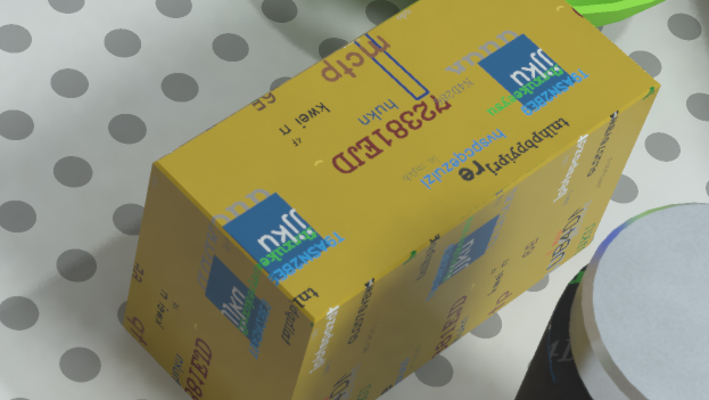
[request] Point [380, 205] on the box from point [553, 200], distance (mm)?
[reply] 65 millimetres
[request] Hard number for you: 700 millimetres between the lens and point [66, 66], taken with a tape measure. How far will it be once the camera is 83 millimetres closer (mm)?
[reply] 617 millimetres
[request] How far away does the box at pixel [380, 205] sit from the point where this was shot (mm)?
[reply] 593 millimetres
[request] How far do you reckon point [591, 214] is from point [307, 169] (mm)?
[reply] 112 millimetres
